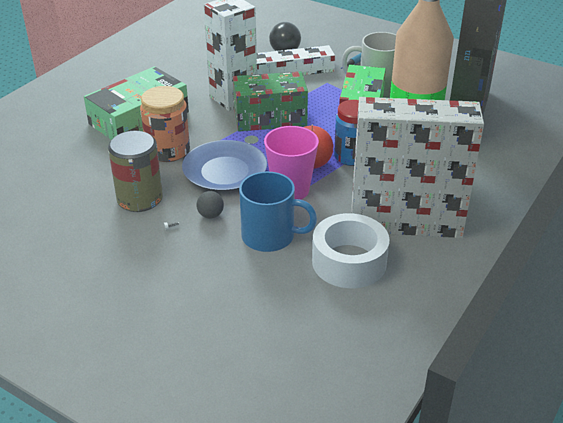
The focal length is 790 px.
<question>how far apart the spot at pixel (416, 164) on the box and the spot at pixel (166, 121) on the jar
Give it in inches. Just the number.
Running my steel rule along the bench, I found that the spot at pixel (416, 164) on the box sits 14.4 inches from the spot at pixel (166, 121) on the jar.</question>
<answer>14.4</answer>
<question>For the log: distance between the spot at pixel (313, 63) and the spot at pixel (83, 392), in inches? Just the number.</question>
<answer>28.7</answer>
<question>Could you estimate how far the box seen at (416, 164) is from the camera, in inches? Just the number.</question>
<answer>37.9</answer>
